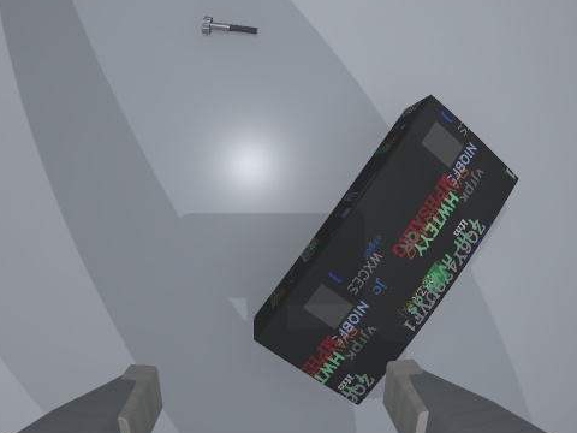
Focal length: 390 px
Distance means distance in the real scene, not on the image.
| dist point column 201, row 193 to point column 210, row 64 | 6.8 centimeters. |
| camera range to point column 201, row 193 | 19.6 centimeters. |
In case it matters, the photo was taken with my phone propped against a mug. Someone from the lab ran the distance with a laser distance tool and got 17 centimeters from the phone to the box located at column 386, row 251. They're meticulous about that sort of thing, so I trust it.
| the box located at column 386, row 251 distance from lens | 17 centimeters. |
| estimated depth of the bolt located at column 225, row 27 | 18.7 centimeters. |
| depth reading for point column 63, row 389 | 19.5 centimeters. |
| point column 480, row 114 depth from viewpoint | 20.8 centimeters. |
